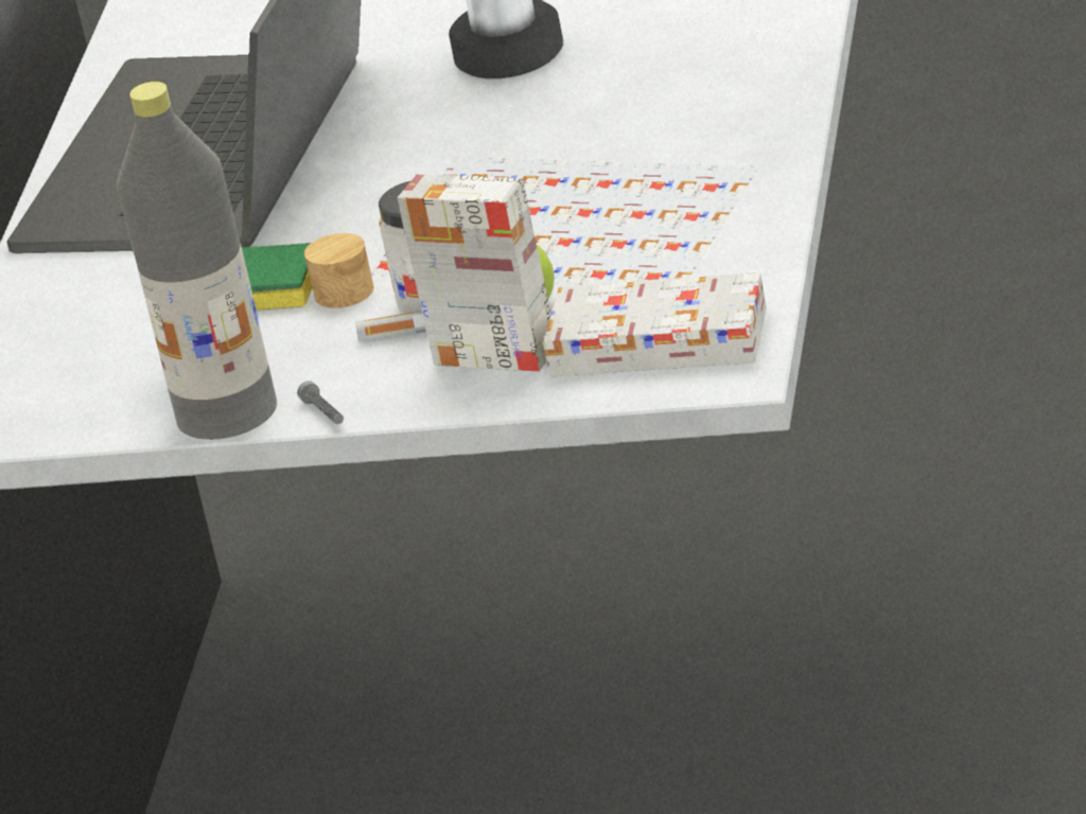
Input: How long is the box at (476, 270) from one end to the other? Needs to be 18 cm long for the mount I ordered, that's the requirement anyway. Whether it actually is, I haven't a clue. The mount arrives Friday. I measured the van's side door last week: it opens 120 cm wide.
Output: Approx. 17 cm.
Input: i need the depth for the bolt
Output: Approx. 397 cm.
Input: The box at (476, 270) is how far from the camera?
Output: Approx. 393 cm.
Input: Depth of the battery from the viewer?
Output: Approx. 405 cm.
